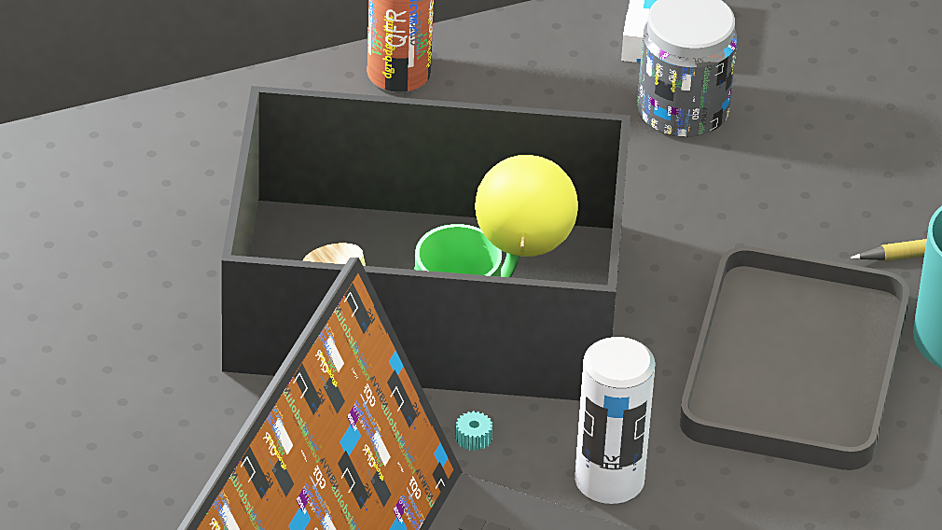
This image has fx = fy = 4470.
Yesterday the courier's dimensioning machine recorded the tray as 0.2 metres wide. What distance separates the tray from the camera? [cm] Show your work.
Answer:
Actual span ≈ 20.0 cm (as stated)
Opposite edges: (699, 339), (892, 375)
Span in the image = √((892 − 699)² + (375 − 339)²) = 196 px
Depth = focal length × actual span / span in the image = 4470 × 20.0 / 196 = 456.1 cm
